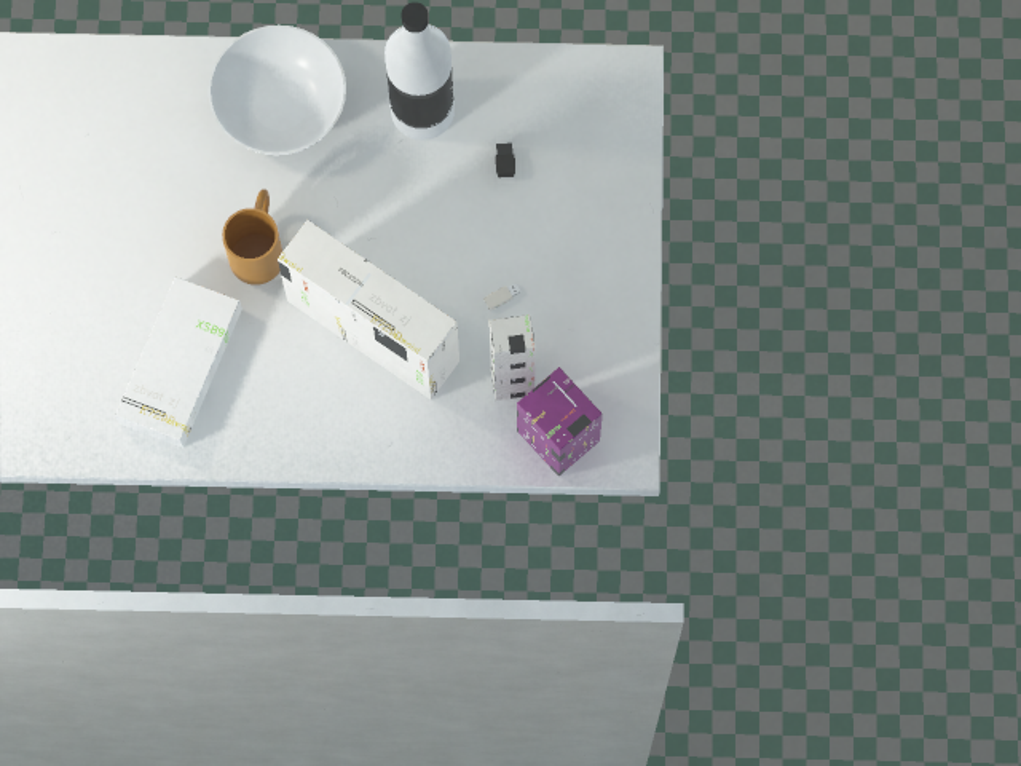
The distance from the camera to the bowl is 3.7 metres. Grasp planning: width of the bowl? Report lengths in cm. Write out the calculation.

Distance = 370.0 cm, as given
Edges: (208, 90), (345, 90)
Size in pixels = 345 − 208 = 137 px
Focal length ≈ 3130 px
Real size = distance × size in pixels ÷ focal length = 370.0 × 137 ÷ 3130 = 16.2 cm
